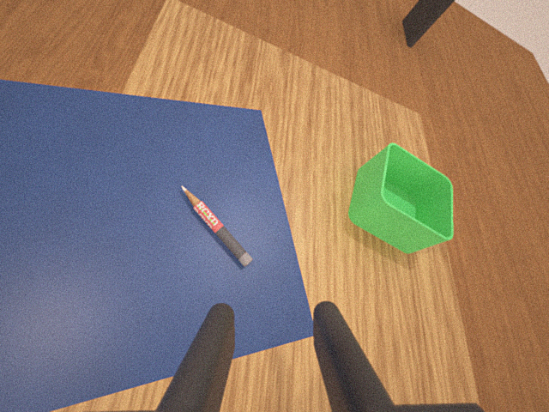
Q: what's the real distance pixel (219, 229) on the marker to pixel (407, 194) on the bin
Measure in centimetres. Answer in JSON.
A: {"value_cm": 36.5}
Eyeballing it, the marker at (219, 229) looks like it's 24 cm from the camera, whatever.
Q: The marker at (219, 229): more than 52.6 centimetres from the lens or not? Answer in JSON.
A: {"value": false}
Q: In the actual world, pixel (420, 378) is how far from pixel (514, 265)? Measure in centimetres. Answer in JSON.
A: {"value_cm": 228.5}
